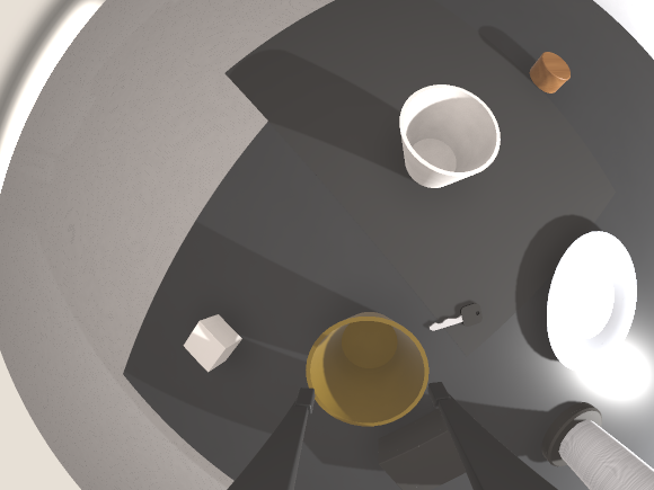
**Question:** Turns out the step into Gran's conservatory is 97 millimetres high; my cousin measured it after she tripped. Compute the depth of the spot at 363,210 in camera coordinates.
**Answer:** 253 millimetres

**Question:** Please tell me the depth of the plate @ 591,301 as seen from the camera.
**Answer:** 201 millimetres

